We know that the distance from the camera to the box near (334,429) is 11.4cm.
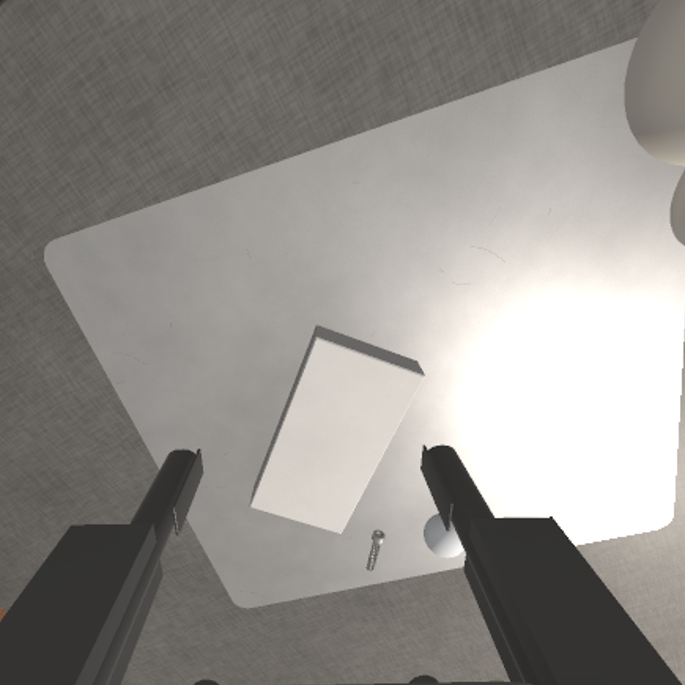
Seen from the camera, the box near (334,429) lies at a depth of 11.4cm.
